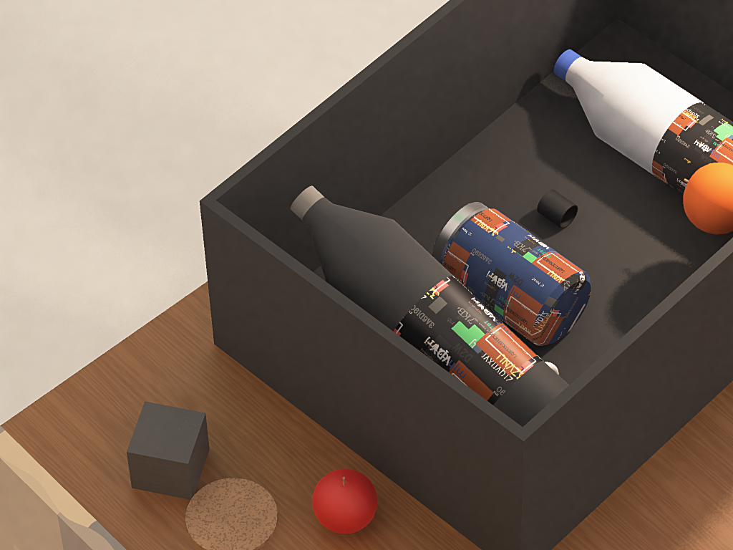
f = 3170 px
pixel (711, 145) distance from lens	312 centimetres
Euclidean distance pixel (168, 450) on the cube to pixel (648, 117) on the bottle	60 centimetres
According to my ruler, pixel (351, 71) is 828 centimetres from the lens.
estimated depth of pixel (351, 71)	828 centimetres
